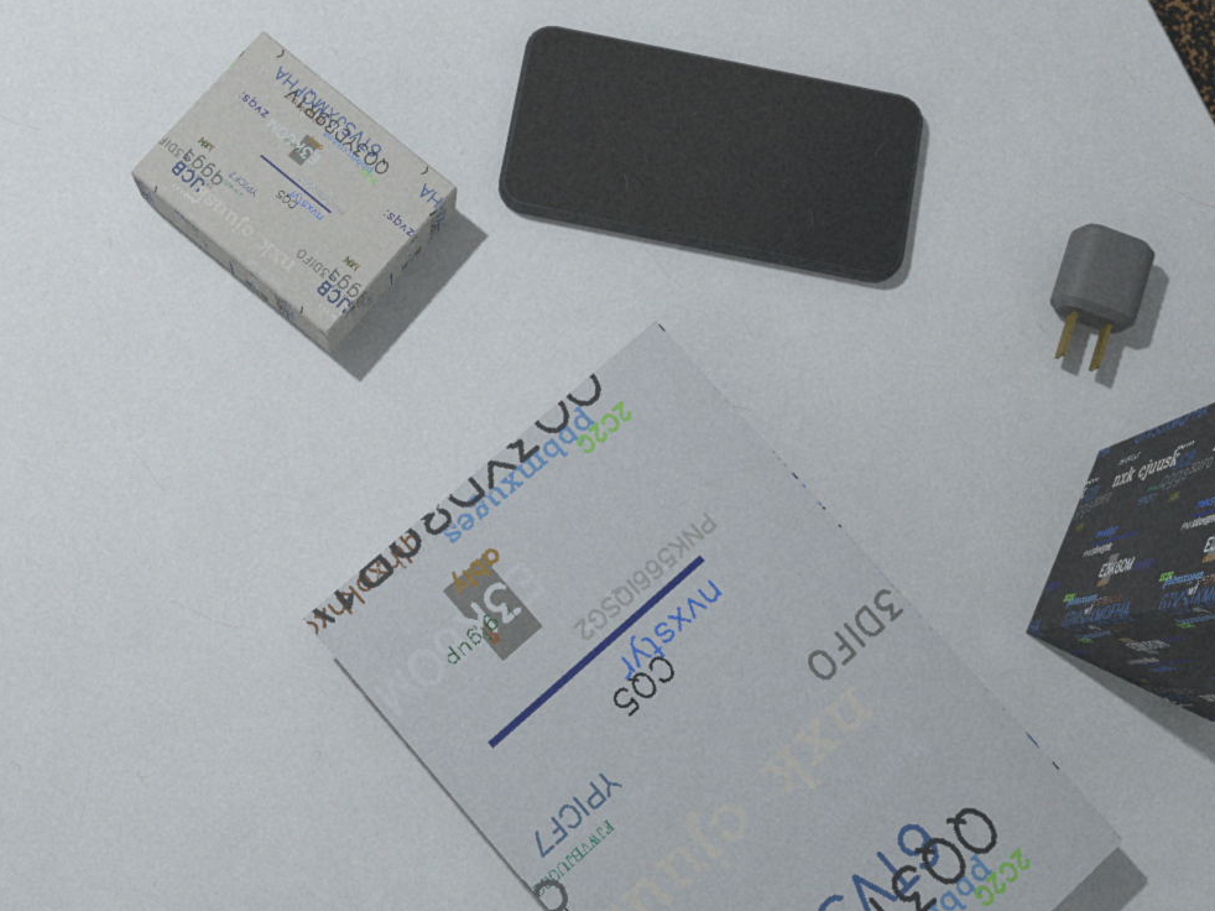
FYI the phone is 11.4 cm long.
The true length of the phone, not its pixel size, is 11.4 cm.
